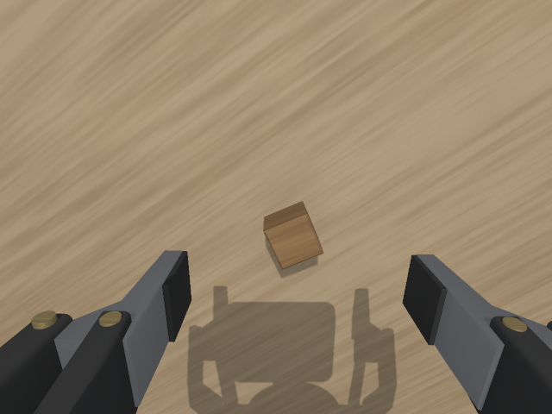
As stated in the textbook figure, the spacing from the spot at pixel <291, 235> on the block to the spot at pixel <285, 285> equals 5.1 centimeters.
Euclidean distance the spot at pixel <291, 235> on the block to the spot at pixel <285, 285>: 5.1 centimeters
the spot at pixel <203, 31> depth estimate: 14.7 centimeters
